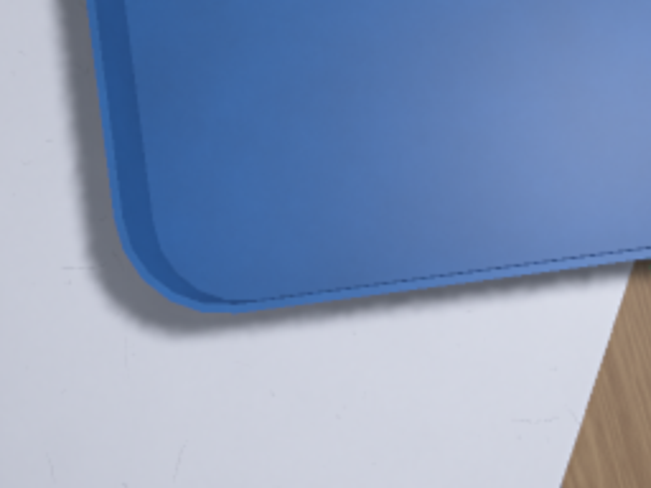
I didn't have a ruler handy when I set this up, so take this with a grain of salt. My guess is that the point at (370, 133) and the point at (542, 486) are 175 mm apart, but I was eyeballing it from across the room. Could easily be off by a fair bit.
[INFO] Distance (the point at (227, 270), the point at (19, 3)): 142 mm.
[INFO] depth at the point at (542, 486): 349 mm.
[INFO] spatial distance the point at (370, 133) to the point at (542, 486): 154 mm.
